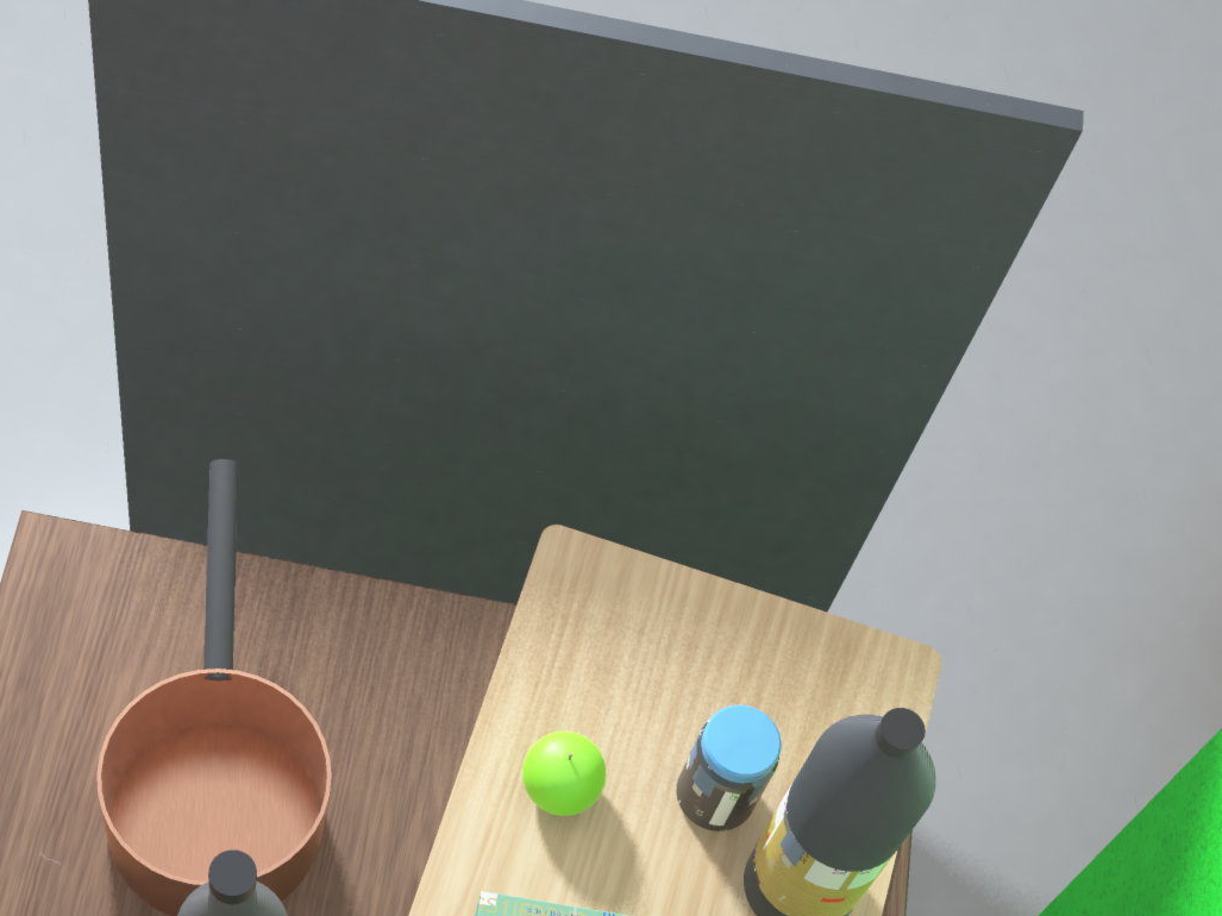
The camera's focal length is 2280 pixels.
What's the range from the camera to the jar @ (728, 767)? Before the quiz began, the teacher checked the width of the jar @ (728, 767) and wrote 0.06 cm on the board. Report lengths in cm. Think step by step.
0.06 cm can't be right, so I'll go by the picture.
Real size ≈ 6.1 cm
Opposite edges: (692, 749), (766, 786)
Size in pixels = sqrt((766 - 692)^2 + (786 - 749)^2) = 83 px
Distance from the camera = focal length * real size / size in pixels = 2280 * 6.1 / 83 = 167.6 cm
